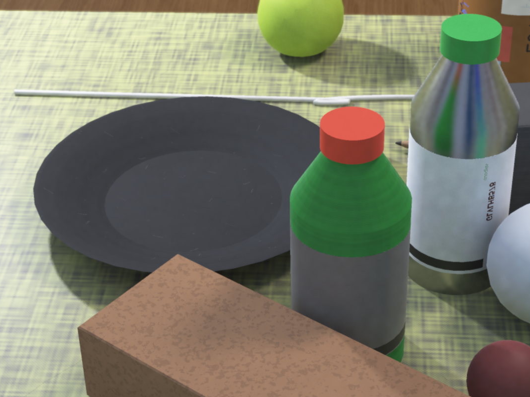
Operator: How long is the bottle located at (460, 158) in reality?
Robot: 15.7 cm or so.
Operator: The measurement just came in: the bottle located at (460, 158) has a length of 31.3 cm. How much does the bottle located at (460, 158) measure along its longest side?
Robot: That's given as 31.3 cm.
